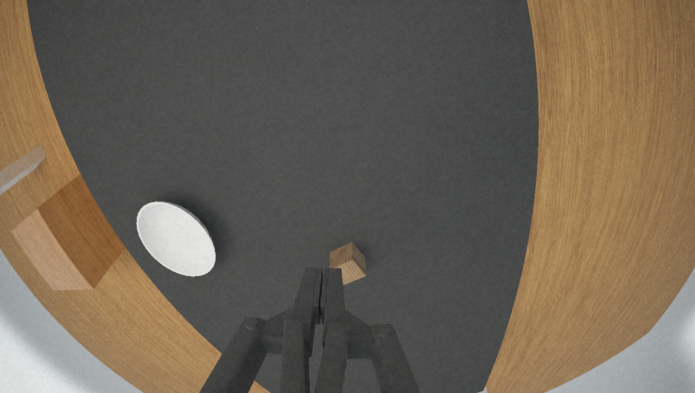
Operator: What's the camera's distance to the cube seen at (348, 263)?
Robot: Around 293 mm.
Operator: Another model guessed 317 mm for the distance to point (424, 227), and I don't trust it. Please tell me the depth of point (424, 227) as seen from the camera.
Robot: Around 306 mm.
